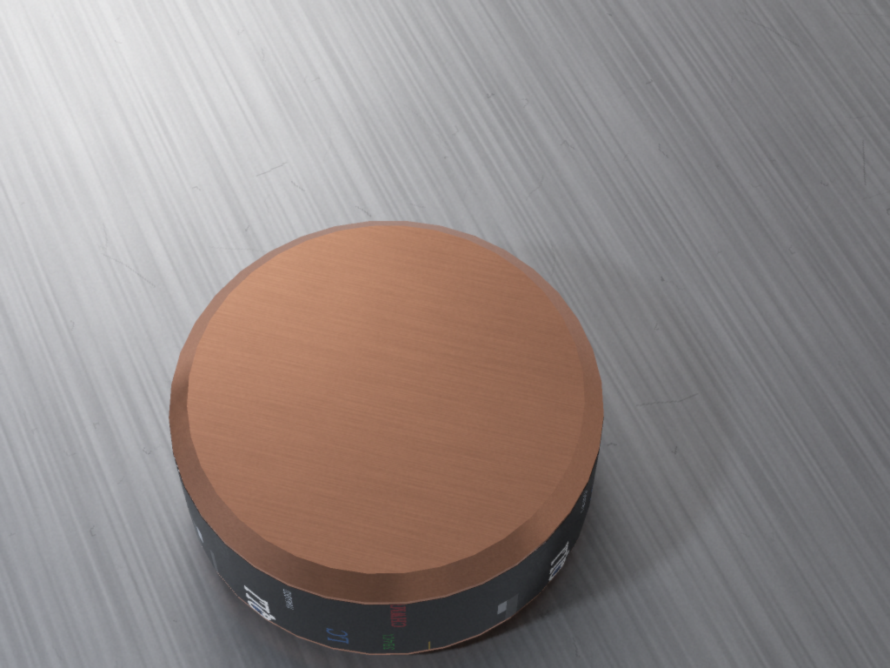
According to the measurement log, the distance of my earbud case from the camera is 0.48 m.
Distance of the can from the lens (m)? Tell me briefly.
That's 0.336 m.

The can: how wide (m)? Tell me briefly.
Looks like 0.083 m.

